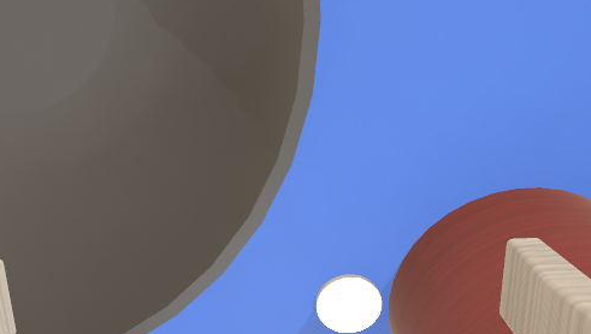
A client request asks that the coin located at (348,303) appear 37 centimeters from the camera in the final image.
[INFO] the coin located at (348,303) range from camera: 19 centimeters
